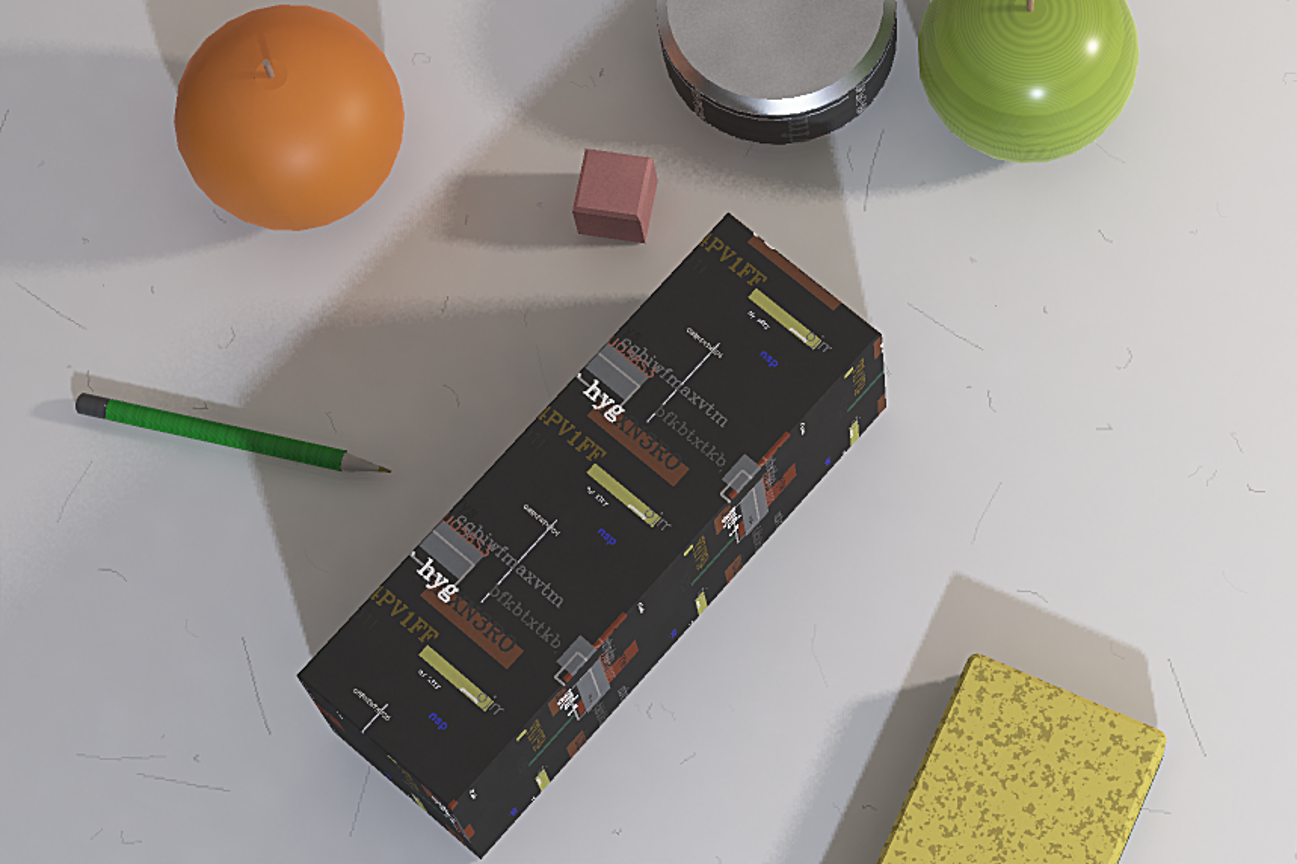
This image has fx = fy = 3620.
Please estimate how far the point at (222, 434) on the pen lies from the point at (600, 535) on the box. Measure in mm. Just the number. 165
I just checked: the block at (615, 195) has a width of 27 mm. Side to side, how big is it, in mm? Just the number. 27
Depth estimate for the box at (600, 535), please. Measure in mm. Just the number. 1168
